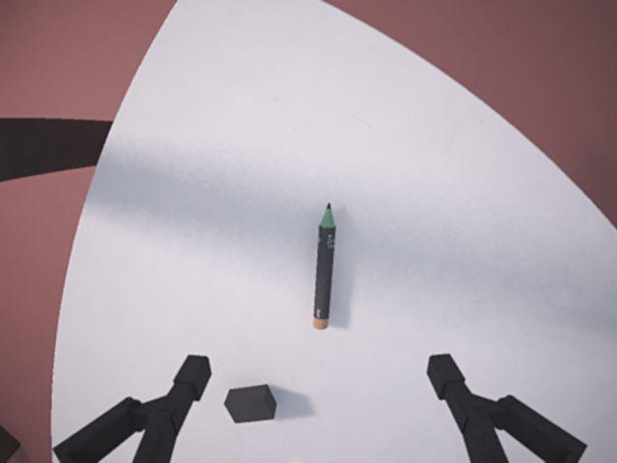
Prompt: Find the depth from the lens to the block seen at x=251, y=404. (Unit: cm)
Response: 32.4

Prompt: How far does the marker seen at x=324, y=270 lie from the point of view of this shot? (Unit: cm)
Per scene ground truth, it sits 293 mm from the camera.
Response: 29.3

